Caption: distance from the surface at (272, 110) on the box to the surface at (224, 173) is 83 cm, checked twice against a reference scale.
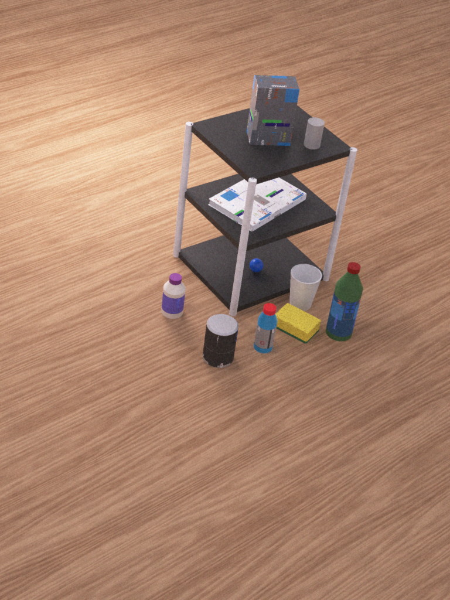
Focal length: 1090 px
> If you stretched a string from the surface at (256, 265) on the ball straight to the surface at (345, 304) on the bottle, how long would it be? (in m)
0.36 m.
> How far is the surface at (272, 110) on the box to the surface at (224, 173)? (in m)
0.83 m.
